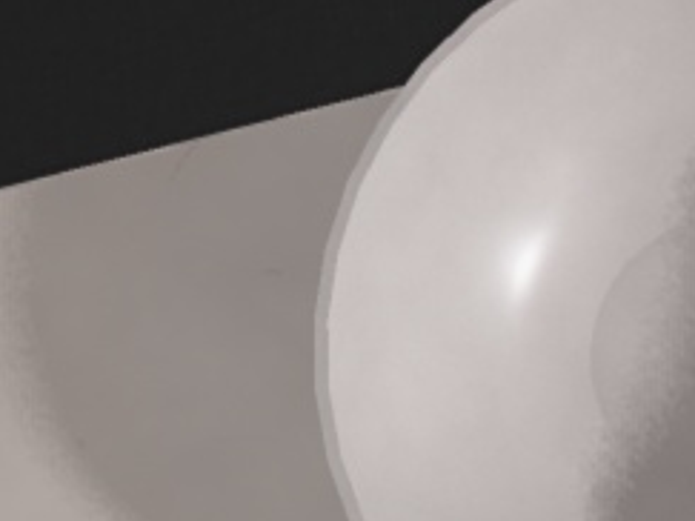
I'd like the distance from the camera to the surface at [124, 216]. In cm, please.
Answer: 31.2
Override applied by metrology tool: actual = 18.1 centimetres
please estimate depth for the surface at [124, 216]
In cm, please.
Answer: 18.1
